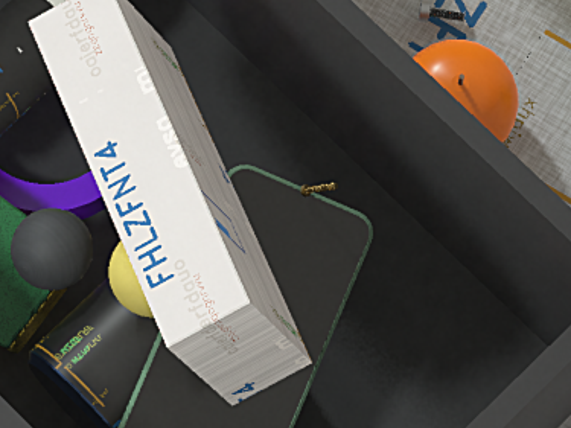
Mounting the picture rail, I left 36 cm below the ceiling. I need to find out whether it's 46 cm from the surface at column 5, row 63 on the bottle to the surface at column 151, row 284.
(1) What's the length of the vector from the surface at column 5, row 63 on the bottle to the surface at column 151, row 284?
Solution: 21 cm
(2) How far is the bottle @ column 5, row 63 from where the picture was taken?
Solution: 186 cm
